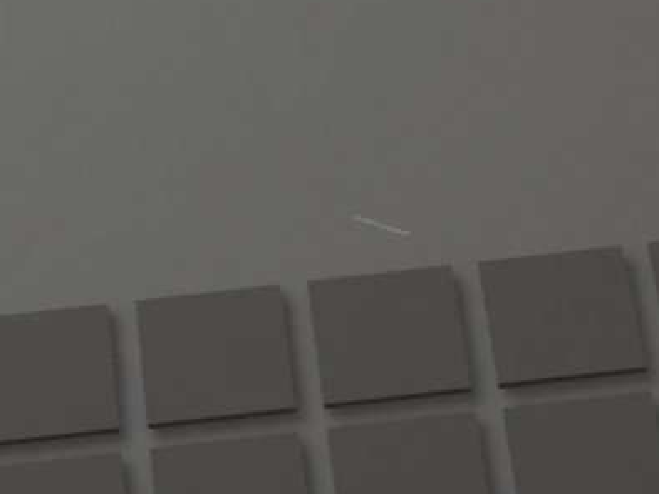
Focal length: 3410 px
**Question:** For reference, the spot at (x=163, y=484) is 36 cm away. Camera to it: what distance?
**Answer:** 36 cm

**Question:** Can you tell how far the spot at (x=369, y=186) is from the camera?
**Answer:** 38.2 cm

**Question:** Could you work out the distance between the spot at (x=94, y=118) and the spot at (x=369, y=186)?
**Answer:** 3.3 cm

